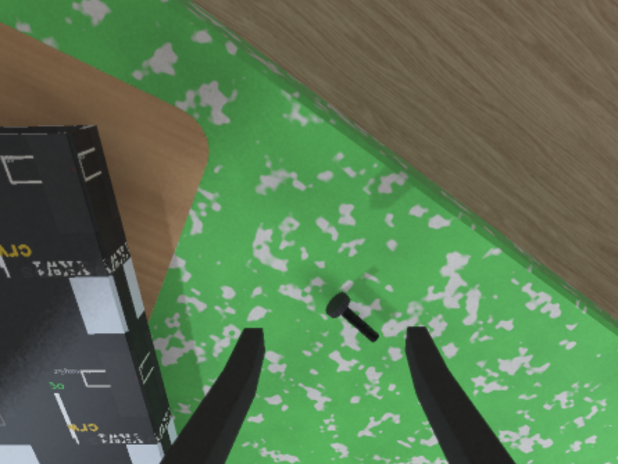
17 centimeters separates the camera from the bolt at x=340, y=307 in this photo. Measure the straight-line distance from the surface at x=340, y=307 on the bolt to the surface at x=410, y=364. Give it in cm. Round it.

about 4 centimeters

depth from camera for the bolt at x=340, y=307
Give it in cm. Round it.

17 centimeters

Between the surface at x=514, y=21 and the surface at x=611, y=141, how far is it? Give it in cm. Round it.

about 50 centimeters

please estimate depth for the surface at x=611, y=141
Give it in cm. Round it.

about 124 centimeters

